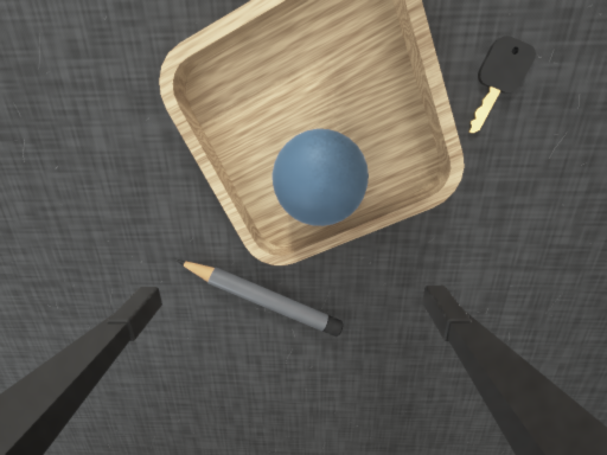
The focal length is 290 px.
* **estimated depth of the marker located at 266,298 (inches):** 9
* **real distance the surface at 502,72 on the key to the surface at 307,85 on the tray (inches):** 5
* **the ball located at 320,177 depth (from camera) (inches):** 6
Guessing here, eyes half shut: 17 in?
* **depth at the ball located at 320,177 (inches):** 6
